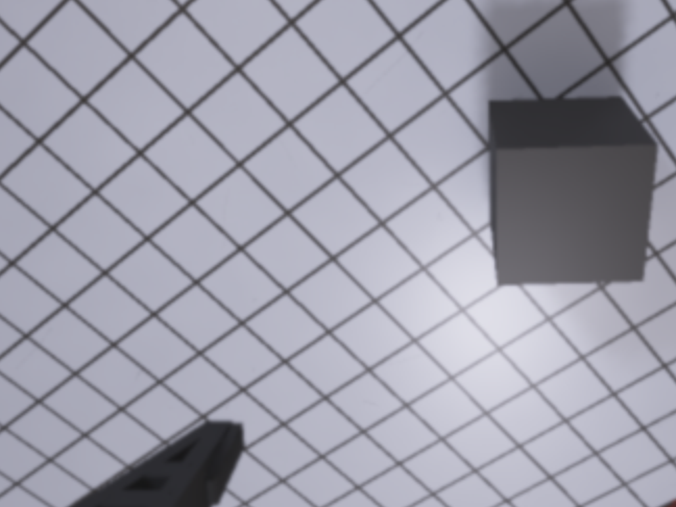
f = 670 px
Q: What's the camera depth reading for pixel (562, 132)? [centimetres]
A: 15.5 centimetres
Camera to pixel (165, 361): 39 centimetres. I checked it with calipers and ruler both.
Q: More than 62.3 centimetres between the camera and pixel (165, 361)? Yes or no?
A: no
